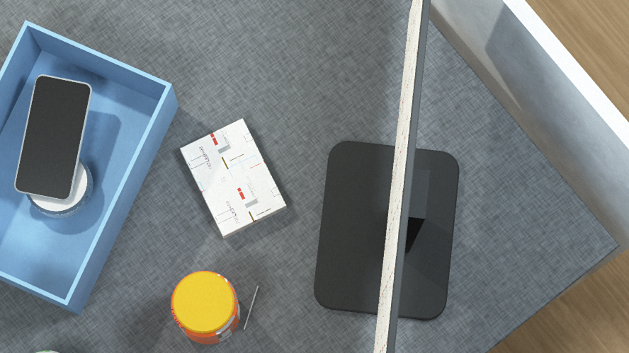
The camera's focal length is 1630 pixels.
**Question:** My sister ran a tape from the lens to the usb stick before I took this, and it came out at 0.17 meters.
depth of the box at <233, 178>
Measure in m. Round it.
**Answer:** 2.1 meters.

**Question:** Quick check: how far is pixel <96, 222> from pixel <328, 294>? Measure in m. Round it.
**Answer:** 0.3 meters.

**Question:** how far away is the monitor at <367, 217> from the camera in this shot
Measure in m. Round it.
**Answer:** 2.1 meters.

